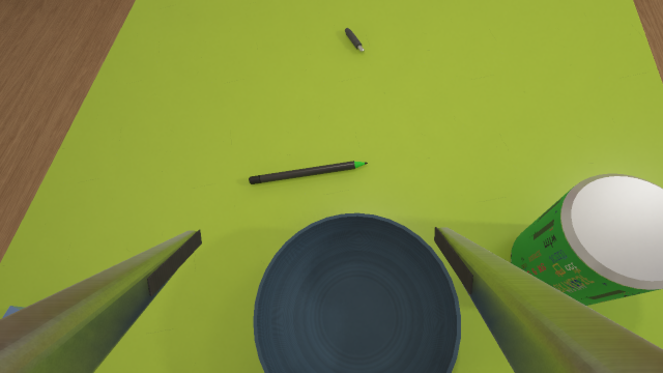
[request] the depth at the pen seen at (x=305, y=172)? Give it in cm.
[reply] 37.4 centimeters.
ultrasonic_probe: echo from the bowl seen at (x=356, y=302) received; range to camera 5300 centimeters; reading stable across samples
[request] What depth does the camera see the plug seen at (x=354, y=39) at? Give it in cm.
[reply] 44.7 centimeters.
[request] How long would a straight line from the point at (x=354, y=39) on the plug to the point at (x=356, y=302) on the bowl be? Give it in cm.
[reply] 32.5 centimeters.
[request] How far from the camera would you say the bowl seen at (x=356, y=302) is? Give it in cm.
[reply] About 31.3 centimeters, going by the photo. Is 5300 centimeters a typo?
